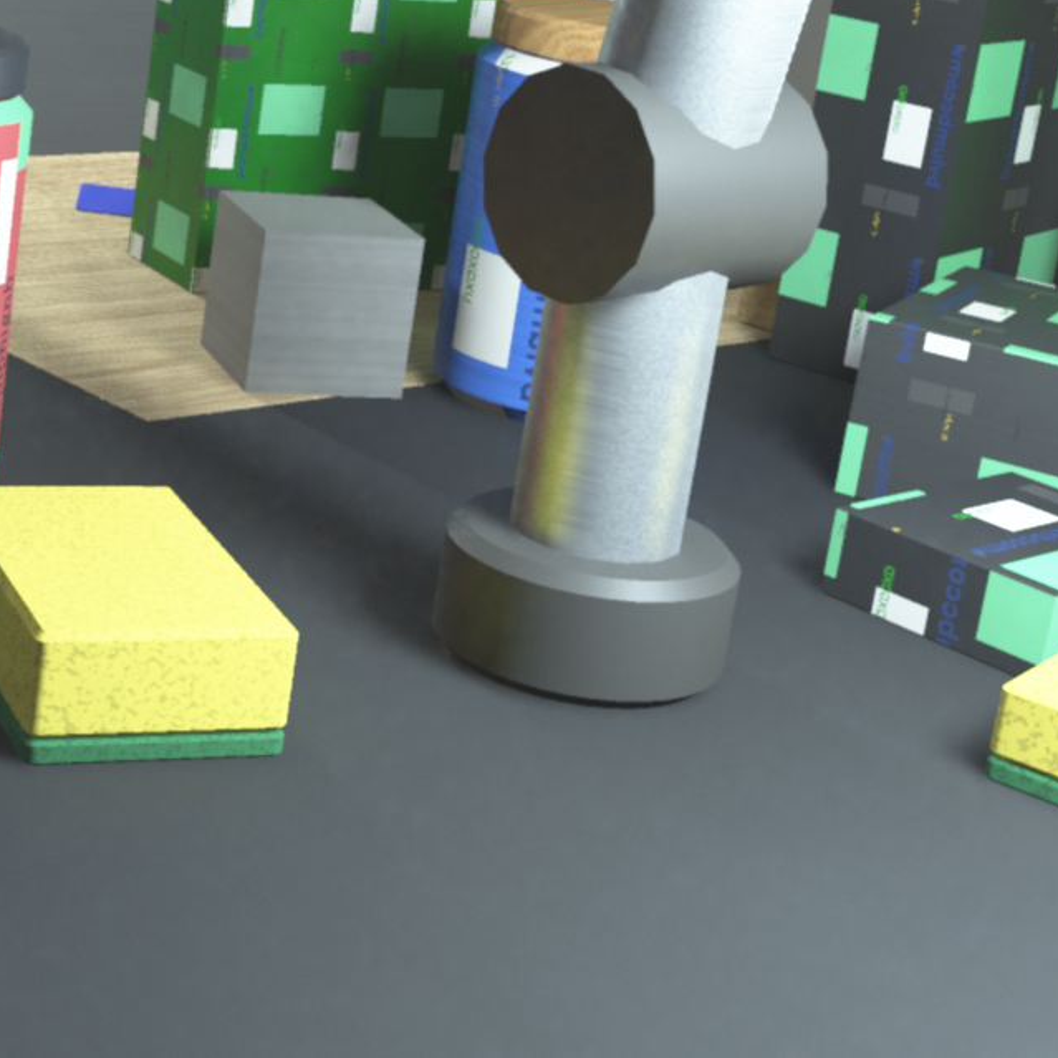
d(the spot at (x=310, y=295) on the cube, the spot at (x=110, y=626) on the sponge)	31.4 cm
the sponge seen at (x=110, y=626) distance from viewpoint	58.5 cm
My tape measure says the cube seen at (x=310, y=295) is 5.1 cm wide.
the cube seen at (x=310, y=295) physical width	5.1 cm
